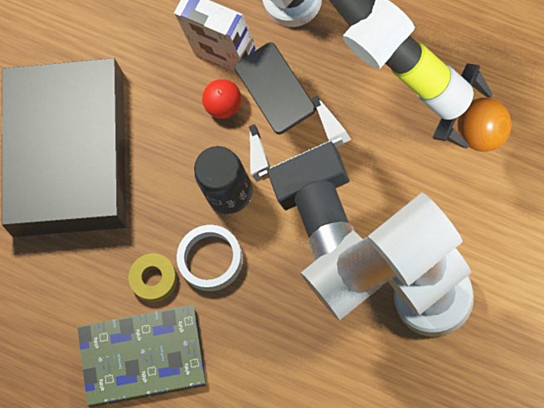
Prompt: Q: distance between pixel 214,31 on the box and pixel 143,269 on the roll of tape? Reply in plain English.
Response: Straight line: 0.38 metres.

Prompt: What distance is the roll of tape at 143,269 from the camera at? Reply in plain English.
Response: The camera is 3.43 metres from the roll of tape at 143,269.

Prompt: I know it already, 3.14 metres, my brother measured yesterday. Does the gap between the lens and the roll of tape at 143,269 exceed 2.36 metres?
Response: yes

